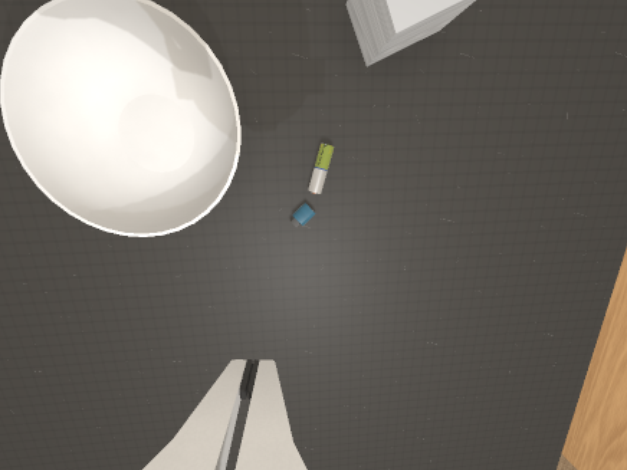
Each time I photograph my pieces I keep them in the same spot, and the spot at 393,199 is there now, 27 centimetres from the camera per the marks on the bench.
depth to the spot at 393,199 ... 27 centimetres.
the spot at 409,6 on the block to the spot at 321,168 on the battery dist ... 12 centimetres.
